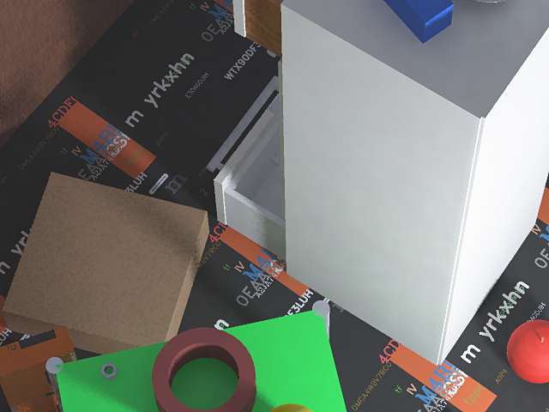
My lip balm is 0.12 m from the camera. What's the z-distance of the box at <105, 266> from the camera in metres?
Approx. 2.47 m.
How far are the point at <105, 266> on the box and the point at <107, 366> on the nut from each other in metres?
Approx. 0.26 m.
